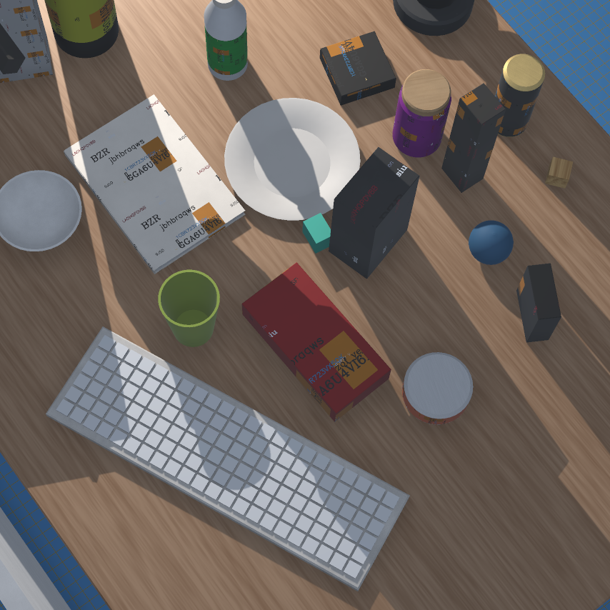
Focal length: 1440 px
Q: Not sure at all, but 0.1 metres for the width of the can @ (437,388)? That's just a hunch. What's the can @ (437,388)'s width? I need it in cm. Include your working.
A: Depth ≈ 175.2 cm
Edge pixels: (402, 388), (472, 388)
Apparent size = 472 - 402 = 70 px
Actual size = depth × apparent size / focal length = 175.2 × 70 / 1440 = 8.5 cm
